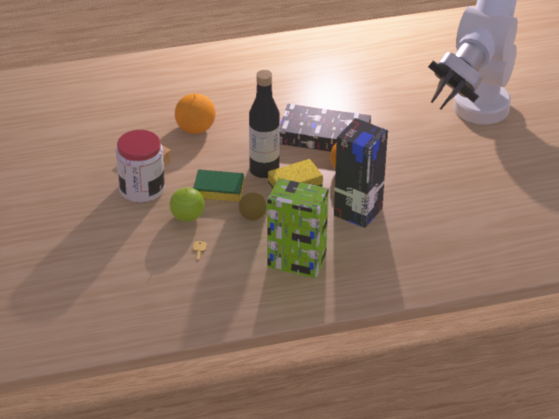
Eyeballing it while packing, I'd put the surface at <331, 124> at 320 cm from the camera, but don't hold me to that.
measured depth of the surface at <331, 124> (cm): 296
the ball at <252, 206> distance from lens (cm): 276
